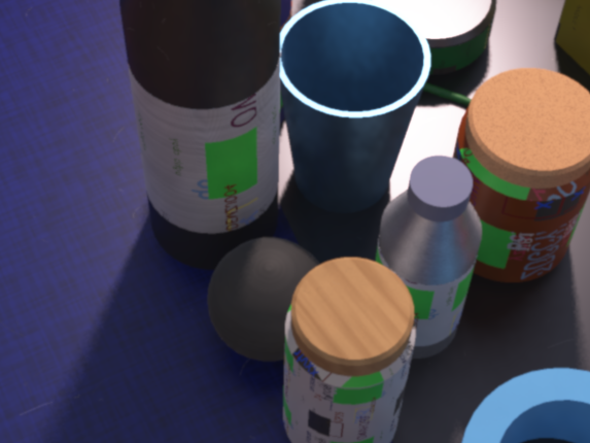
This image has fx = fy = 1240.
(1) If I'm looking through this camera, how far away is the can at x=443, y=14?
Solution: 78.3cm
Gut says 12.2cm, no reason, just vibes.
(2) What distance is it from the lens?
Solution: 78.3cm
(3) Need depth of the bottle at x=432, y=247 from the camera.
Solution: 60.3cm
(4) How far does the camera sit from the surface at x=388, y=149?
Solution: 68.9cm
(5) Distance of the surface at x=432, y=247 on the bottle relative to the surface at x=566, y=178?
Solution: 8.5cm
